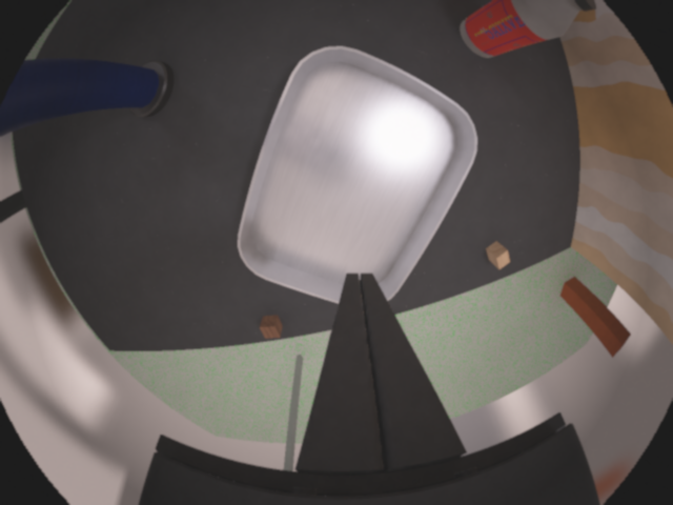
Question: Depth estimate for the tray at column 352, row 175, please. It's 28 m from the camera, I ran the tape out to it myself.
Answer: Roughly 28 centimeters. The 28 m figure must have the wrong number or unit.

